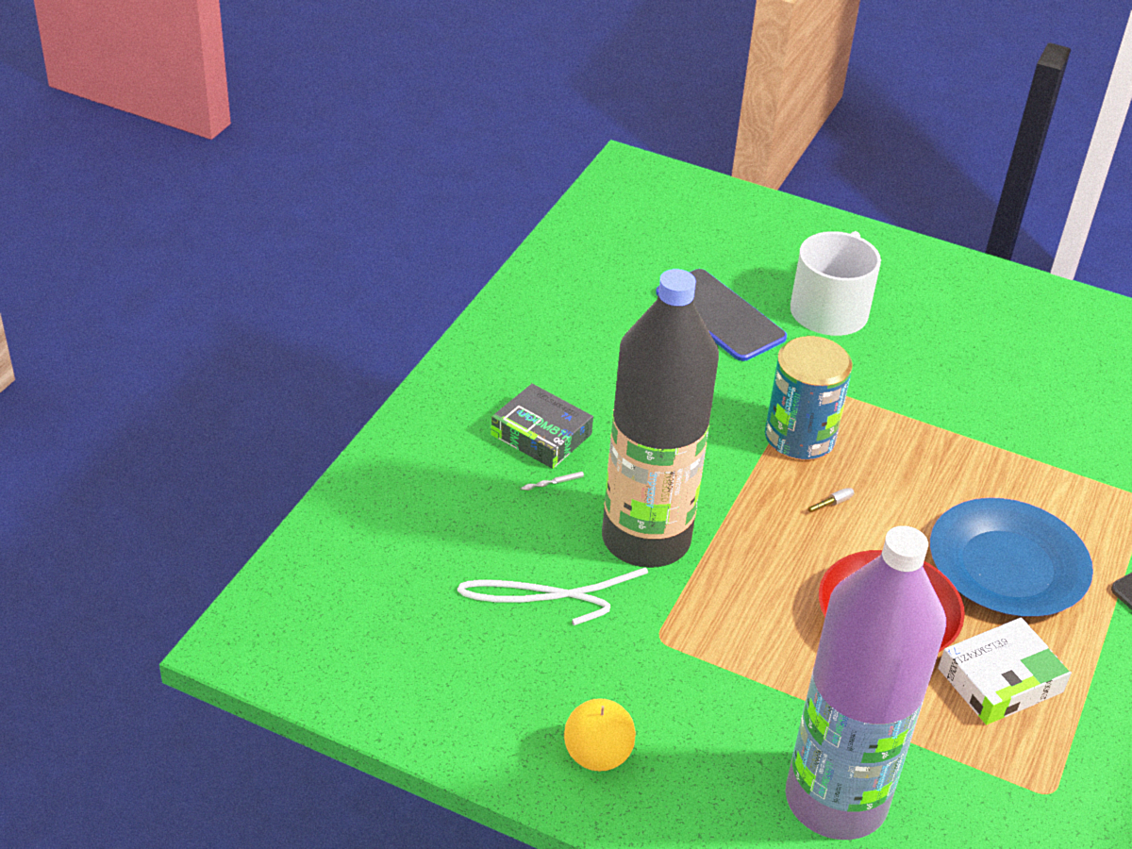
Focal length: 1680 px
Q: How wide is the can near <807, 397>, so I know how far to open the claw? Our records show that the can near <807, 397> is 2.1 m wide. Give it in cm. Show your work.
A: 2.1 m can't be right, so I'll go by the picture.
Depth: about 168.3 cm
Endpoints: (772, 391), (844, 405)
Apparent size = sqrt((844 - 772)^2 + (405 - 391)^2) = 73 px
Actual size = depth * apparent size / focal length = 168.3 * 73 / 1680 = 7.3 cm
